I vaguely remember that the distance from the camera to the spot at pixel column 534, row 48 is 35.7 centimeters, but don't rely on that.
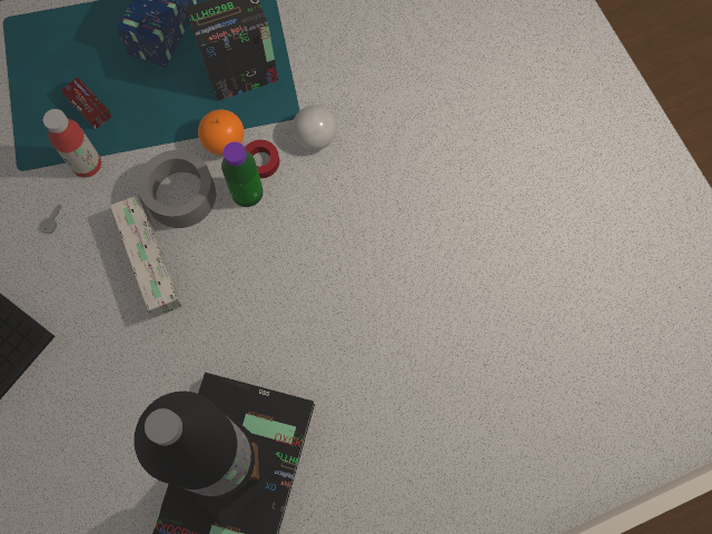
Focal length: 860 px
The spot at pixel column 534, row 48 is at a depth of 136.3 centimeters.
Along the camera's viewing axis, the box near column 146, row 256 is 121.8 centimeters out.
